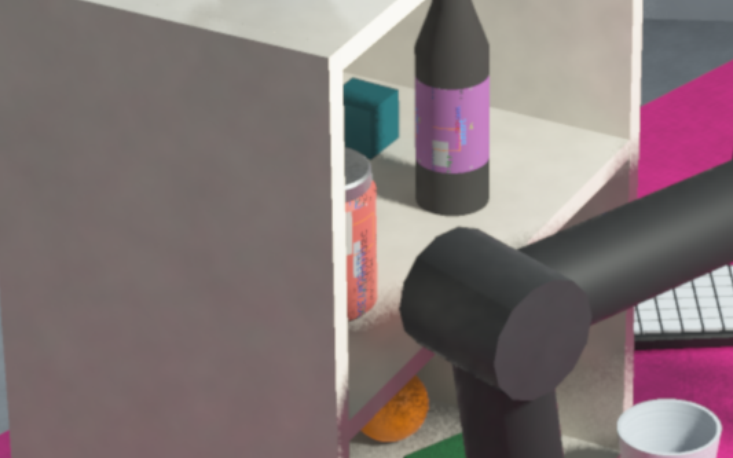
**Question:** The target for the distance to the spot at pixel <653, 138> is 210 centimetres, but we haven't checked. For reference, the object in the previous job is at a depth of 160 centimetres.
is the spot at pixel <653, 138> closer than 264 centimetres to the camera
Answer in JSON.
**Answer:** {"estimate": false}

